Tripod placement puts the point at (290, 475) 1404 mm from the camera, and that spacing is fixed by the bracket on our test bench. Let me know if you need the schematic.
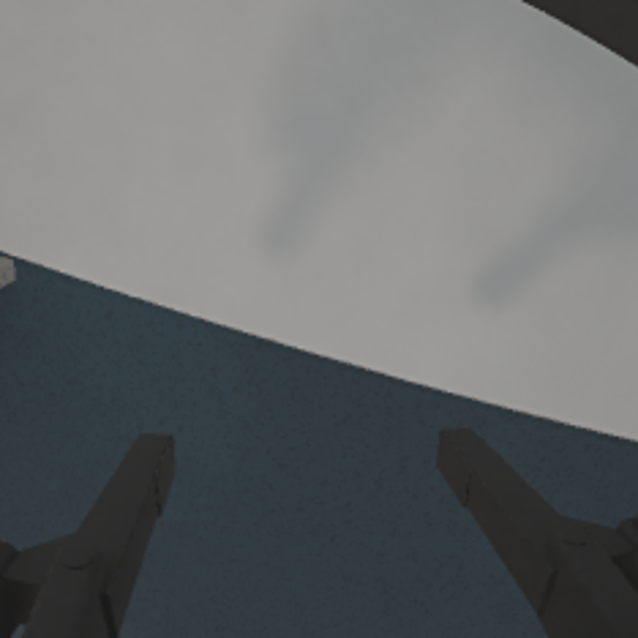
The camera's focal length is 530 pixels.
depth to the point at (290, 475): 1404 mm.
